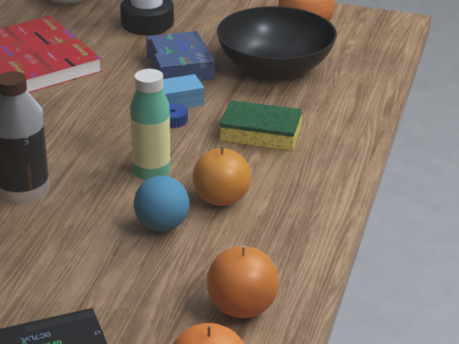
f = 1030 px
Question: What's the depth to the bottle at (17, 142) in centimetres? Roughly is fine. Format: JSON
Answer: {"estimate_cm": 106}

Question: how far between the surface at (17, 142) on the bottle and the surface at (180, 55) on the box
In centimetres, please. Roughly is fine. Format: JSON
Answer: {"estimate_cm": 34}

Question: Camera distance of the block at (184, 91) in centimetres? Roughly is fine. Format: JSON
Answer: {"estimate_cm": 126}

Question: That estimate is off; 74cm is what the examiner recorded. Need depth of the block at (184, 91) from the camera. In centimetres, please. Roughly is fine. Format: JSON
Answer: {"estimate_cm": 74}

